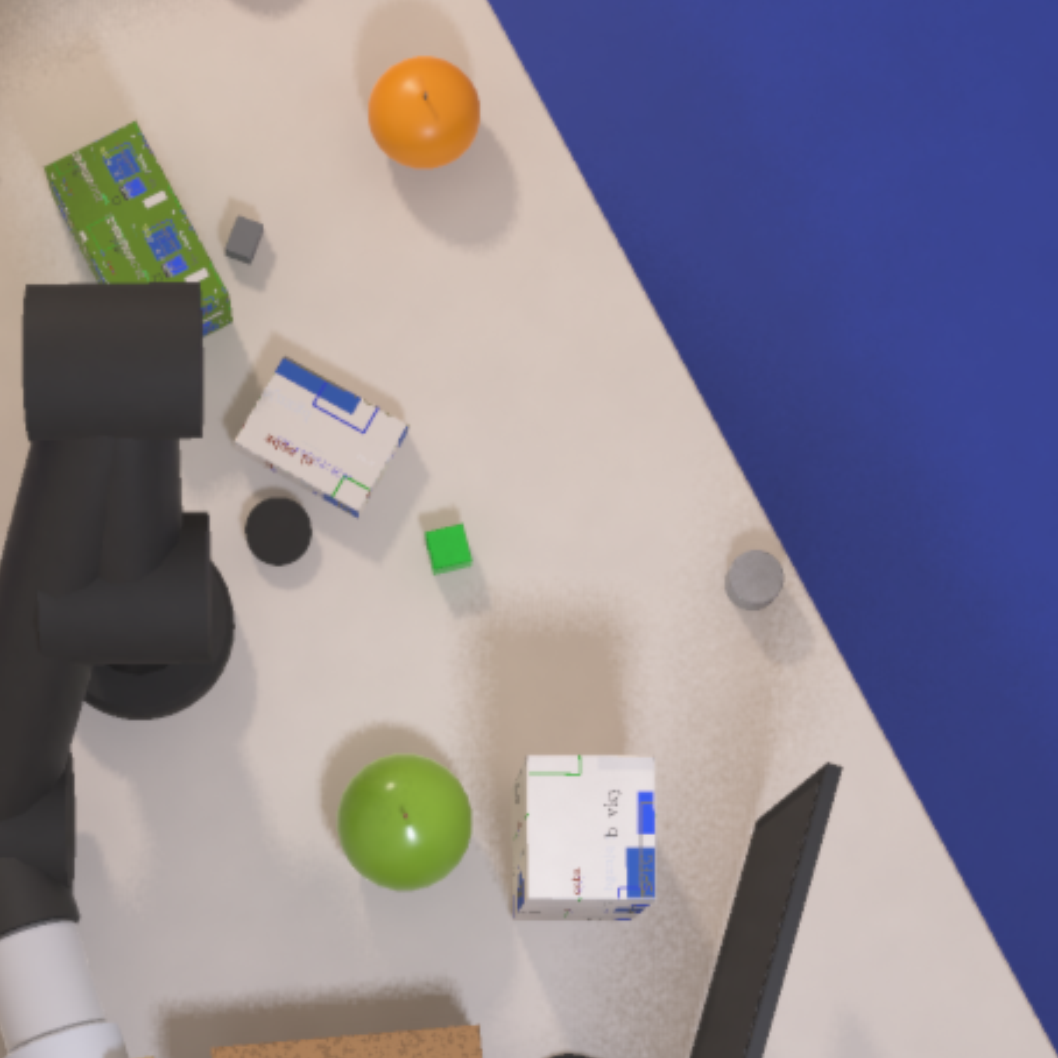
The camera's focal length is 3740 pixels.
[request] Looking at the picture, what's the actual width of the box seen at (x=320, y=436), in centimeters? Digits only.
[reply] 6
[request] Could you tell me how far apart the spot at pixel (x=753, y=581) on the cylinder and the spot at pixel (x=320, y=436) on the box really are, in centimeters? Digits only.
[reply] 27
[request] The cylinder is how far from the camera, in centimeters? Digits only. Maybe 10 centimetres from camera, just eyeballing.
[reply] 224
